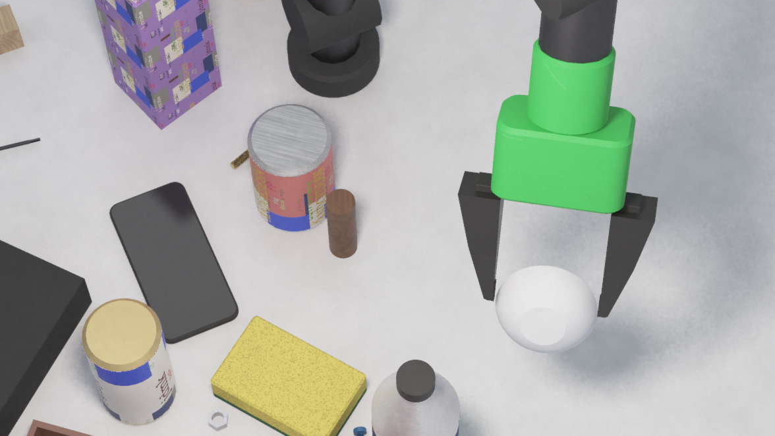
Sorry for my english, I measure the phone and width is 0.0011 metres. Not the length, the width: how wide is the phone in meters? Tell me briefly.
It looks closer to 0.07 metres, so I'd double-check that 0.0011 metres.
